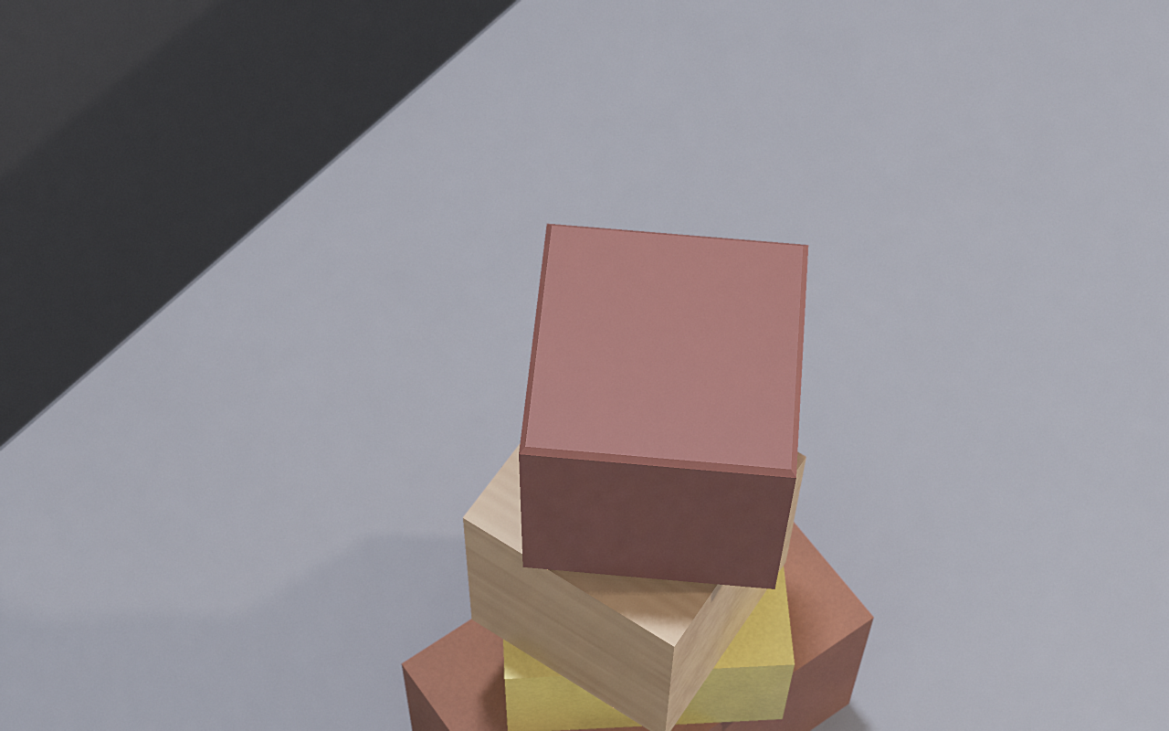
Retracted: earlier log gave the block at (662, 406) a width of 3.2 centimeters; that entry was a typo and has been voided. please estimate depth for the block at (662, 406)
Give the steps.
Actual span ≈ 4.1 cm
Edge pixels: (526, 395), (798, 417)
Span in pixels = √((798 − 526)² + (417 − 395)²) = 273 px
Focal length ≈ 2290 px
Depth = focal length × actual span / span in pixels = 2290 × 4.1 / 273 = 34.4 cm
